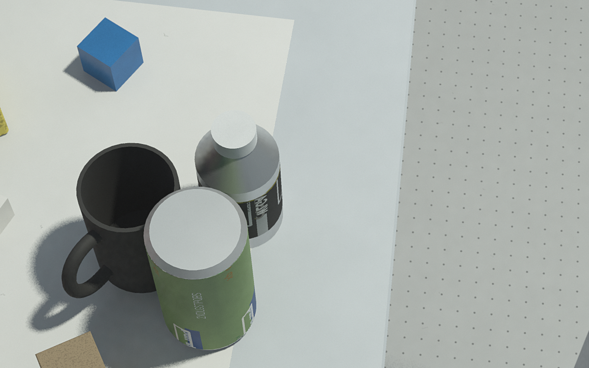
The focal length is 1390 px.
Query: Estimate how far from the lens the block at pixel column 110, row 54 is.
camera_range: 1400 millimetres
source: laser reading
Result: 1400 millimetres
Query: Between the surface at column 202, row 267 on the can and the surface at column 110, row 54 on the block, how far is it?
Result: 340 millimetres
